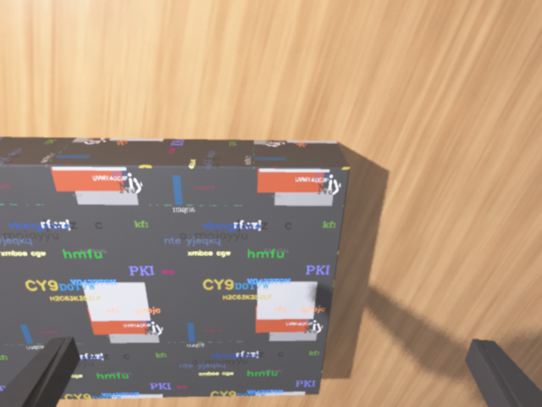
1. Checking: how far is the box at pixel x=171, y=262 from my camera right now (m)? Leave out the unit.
0.222
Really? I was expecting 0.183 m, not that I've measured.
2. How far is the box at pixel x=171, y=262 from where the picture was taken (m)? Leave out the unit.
0.222
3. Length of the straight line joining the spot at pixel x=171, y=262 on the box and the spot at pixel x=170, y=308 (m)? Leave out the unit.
0.034
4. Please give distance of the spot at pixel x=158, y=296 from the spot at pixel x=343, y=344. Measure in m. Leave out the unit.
0.159
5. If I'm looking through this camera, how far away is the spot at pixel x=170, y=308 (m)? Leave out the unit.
0.238
